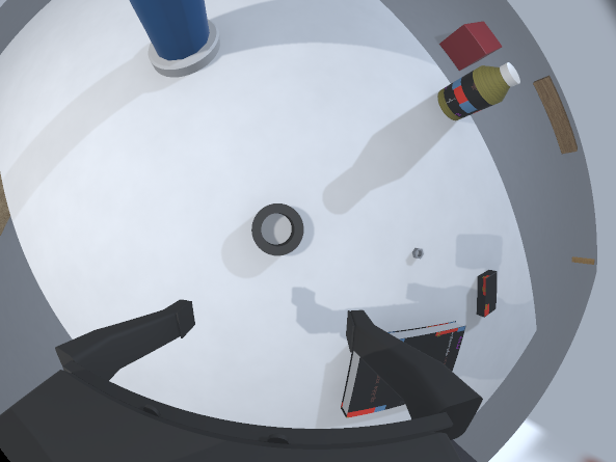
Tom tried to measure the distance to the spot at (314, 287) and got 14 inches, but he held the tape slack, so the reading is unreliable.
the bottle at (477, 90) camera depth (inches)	8.5
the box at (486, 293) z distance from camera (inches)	11.8
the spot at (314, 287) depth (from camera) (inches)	10.1
